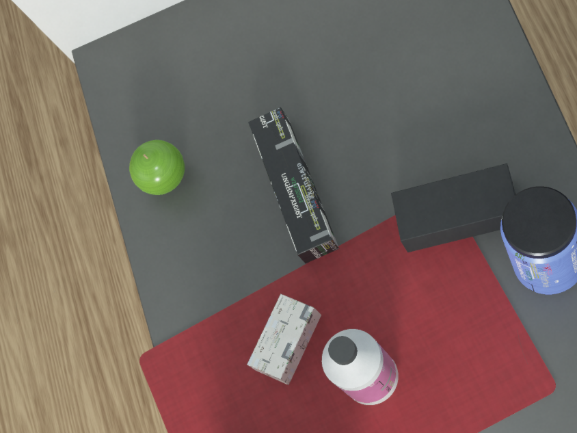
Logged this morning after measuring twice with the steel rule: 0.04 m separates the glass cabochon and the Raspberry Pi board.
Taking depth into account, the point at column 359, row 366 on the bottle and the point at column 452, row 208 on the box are 0.24 m apart.
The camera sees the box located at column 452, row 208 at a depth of 1.43 m.
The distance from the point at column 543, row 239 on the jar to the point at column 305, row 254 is 0.33 m.
